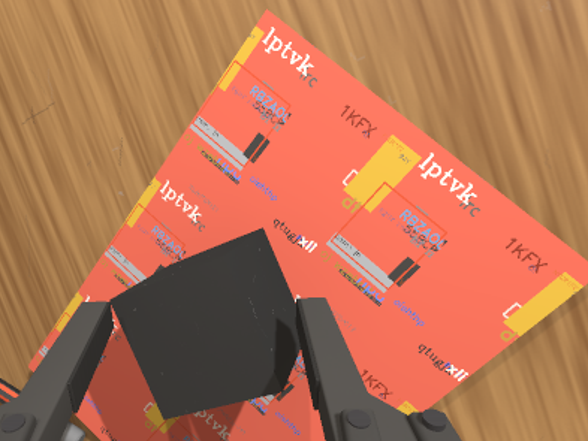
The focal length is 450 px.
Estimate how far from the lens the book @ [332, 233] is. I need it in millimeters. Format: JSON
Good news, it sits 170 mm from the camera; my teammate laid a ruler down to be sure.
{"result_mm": 170}

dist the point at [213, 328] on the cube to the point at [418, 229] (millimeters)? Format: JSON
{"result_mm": 79}

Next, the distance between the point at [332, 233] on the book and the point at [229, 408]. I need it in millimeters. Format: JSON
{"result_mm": 92}

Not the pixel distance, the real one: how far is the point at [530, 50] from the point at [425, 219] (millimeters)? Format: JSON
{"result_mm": 62}

